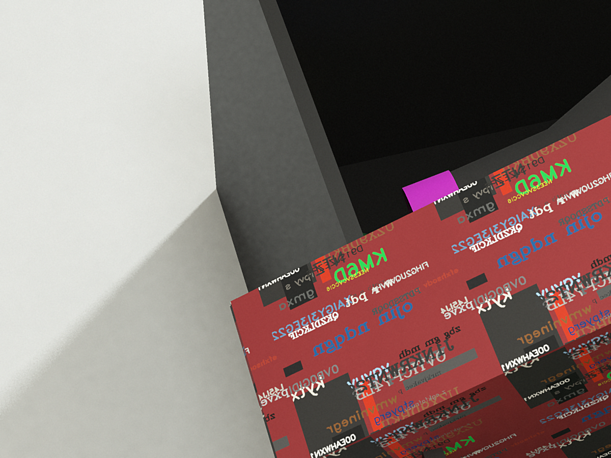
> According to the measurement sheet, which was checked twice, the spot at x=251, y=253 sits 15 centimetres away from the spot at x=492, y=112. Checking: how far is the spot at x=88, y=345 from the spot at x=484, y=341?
32.3 centimetres.
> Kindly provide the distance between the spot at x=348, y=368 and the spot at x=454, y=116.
34.4 centimetres.
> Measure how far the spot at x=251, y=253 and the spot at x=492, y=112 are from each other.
15 centimetres.
